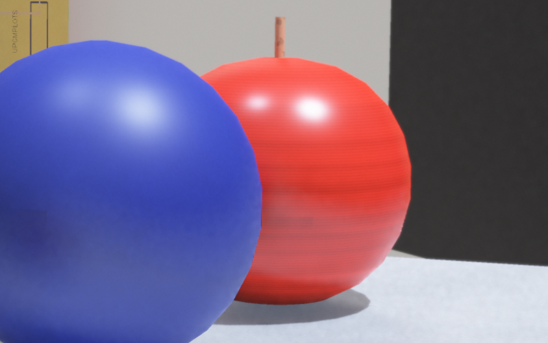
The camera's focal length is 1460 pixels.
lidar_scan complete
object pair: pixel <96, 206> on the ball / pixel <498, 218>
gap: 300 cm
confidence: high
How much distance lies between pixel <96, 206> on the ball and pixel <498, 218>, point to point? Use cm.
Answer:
300
